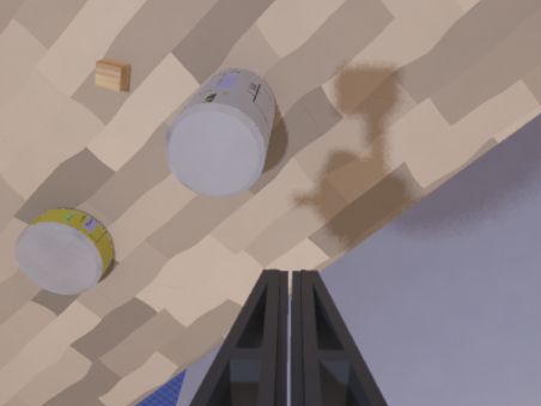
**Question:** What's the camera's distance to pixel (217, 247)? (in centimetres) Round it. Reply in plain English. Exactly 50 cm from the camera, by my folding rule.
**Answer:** The answer is 50 cm.

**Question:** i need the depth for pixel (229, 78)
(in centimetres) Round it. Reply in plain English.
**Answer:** That's 37 cm.

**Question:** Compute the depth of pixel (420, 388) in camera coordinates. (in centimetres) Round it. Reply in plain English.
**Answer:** That's 61 cm.

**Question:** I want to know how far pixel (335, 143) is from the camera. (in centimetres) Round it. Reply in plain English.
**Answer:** 44 cm.

